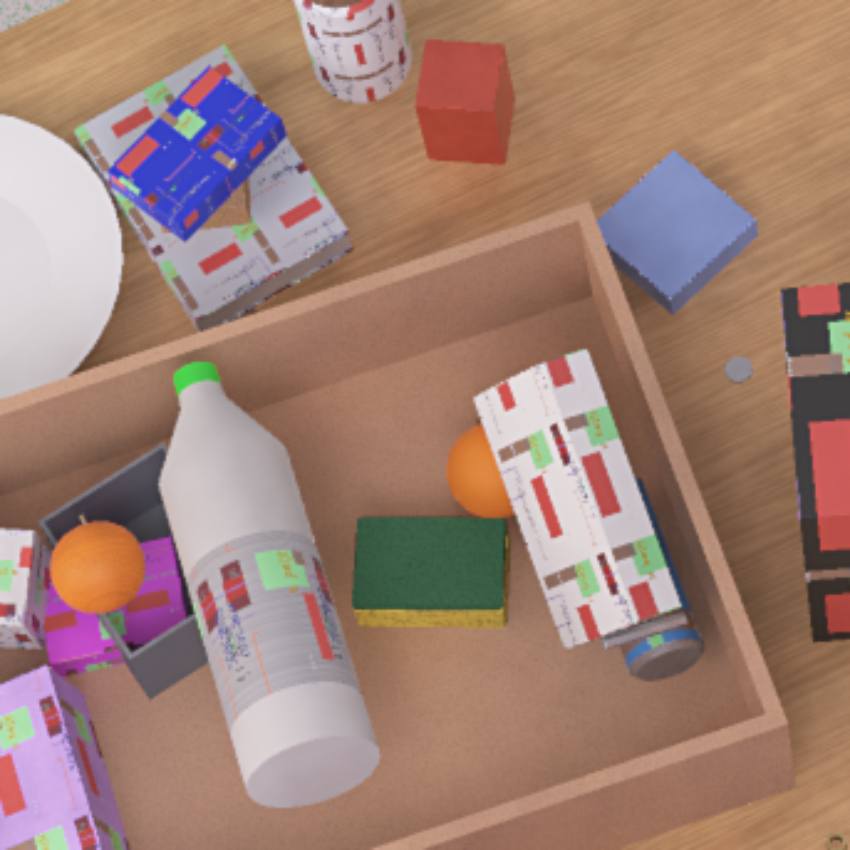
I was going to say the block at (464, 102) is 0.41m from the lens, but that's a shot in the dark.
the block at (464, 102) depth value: 3.06m
